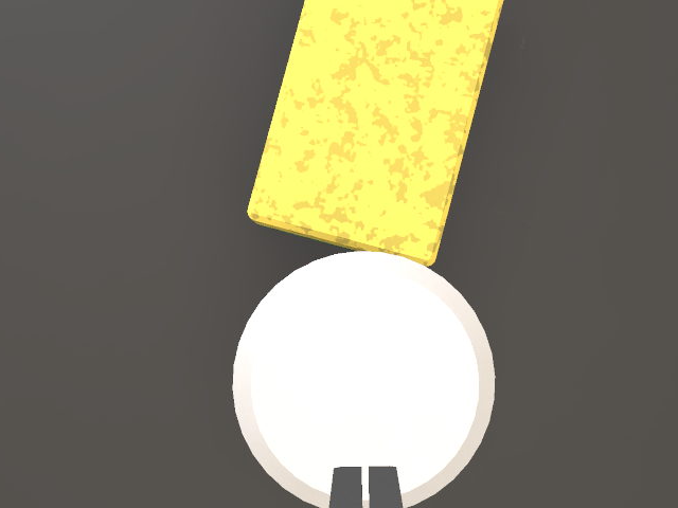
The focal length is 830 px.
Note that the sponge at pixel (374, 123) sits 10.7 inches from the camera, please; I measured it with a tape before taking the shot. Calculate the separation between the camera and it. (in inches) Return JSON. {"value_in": 10.7}
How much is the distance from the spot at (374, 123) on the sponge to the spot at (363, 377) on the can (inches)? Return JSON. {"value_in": 5.1}
